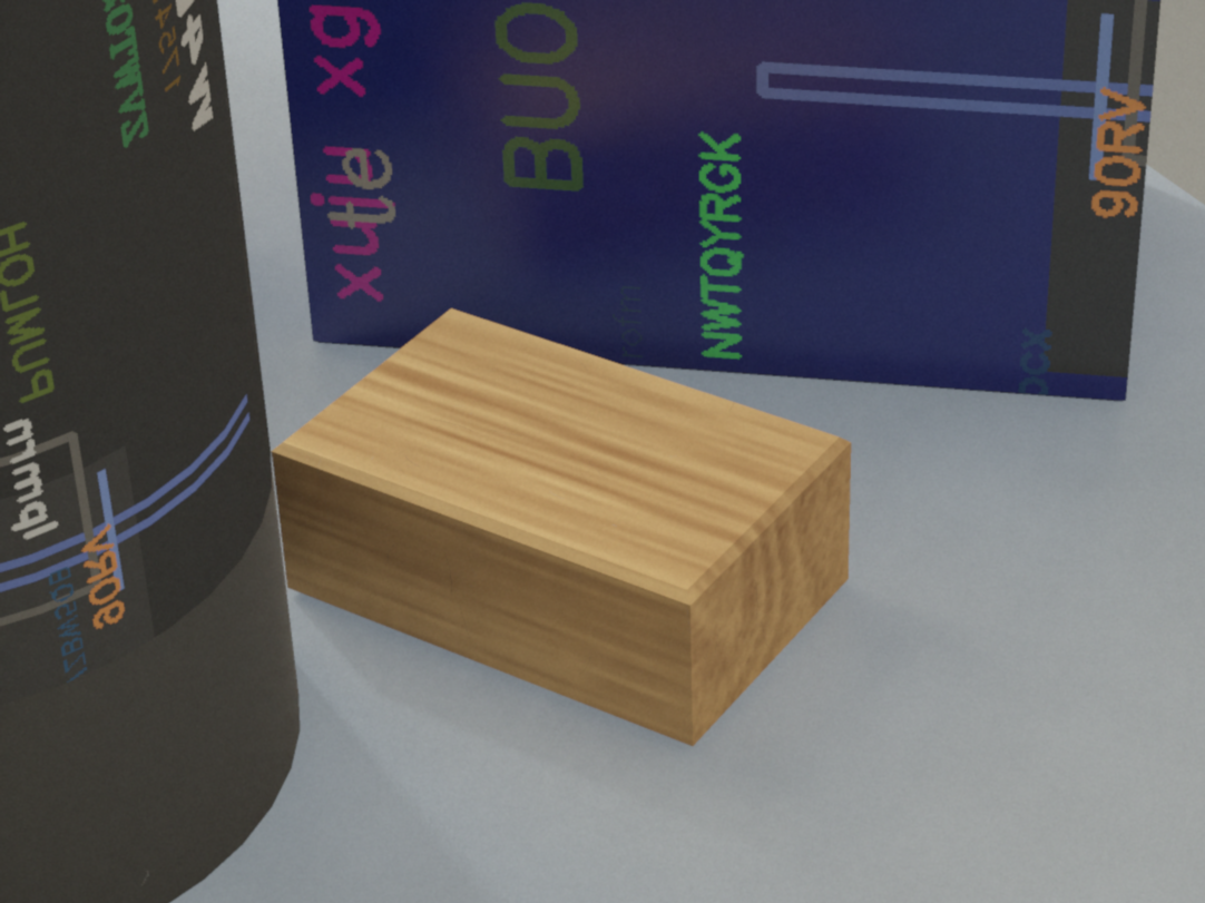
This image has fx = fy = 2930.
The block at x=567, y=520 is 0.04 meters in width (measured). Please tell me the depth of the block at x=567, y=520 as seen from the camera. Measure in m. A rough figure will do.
~0.32 meters
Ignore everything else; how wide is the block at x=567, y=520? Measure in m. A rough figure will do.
0.04 meters
